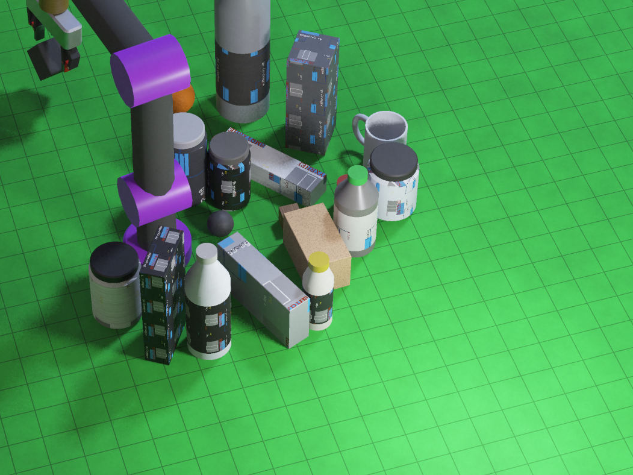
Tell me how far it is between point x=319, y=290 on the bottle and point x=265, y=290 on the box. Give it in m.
0.08

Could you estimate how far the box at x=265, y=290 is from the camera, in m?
2.92

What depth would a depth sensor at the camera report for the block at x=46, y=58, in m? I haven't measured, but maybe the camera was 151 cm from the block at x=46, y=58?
3.2

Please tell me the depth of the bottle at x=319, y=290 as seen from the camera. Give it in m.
2.91

